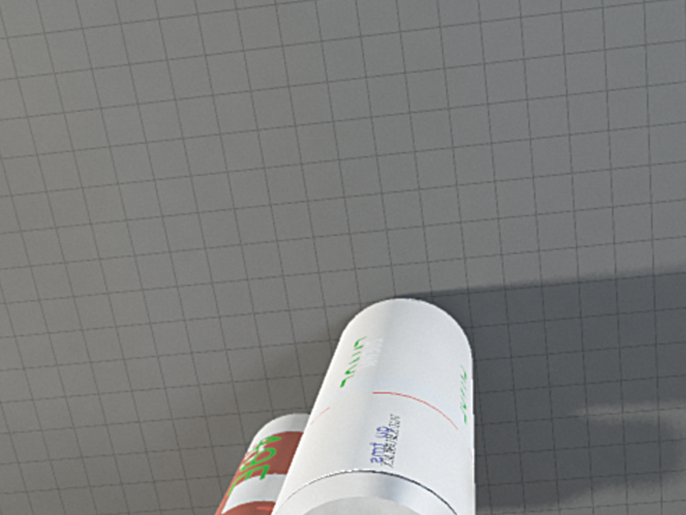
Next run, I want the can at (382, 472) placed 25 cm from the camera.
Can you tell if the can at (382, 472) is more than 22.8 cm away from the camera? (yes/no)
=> No
